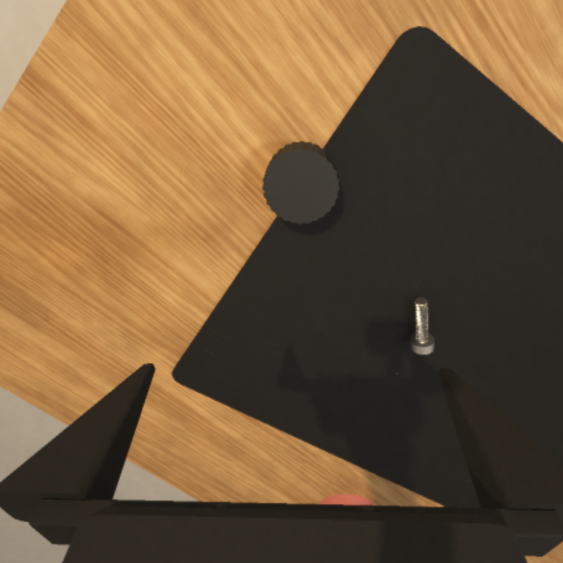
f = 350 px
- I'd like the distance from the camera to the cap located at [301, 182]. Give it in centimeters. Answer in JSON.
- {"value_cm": 25.3}
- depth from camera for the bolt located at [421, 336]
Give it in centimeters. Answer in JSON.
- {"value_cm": 34}
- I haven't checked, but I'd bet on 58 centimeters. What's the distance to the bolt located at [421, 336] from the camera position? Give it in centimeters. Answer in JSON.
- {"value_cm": 34}
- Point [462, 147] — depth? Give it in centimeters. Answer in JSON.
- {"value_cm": 25.9}
